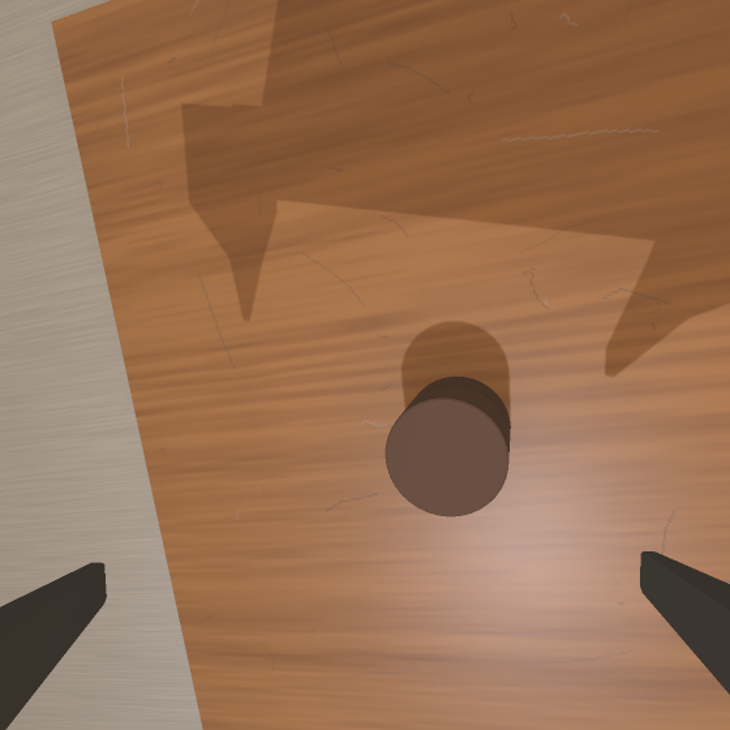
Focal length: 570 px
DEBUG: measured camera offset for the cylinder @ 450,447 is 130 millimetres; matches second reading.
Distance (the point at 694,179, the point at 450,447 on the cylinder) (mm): 85
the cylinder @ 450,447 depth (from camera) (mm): 130
